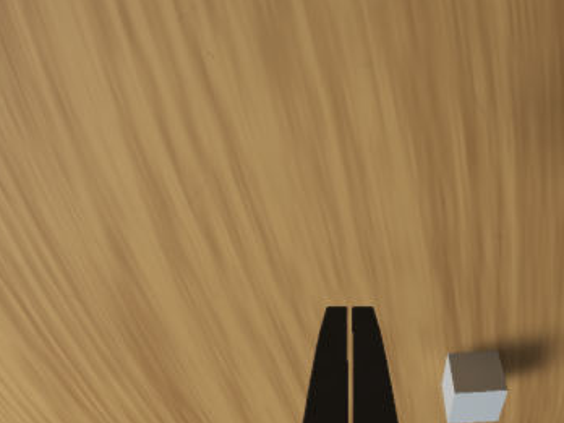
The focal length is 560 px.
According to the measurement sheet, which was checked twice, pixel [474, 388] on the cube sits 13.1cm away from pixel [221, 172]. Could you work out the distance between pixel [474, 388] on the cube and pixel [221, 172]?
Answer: 13.1cm.
